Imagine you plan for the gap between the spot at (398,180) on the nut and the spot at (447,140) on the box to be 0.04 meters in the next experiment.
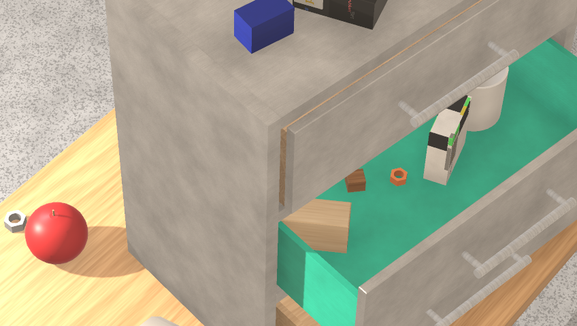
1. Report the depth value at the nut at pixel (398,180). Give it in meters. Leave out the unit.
1.92
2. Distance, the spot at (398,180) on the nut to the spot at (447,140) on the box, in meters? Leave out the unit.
0.09
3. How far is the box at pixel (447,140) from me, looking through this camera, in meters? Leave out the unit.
1.87
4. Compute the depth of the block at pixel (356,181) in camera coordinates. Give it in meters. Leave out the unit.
1.9
